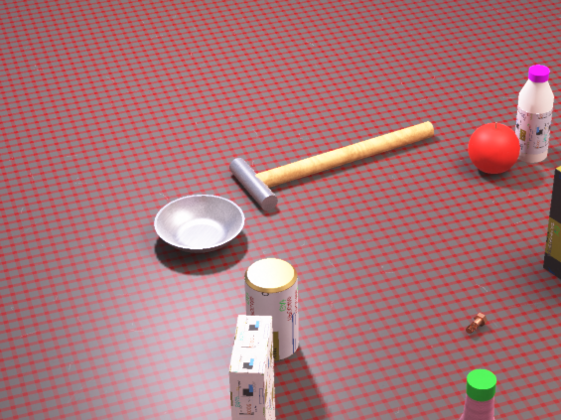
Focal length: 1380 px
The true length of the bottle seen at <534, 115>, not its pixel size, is 0.15 metres.
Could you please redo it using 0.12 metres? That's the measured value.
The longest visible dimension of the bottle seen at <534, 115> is 0.12 metres.
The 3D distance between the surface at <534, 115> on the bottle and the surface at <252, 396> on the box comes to 0.6 metres.
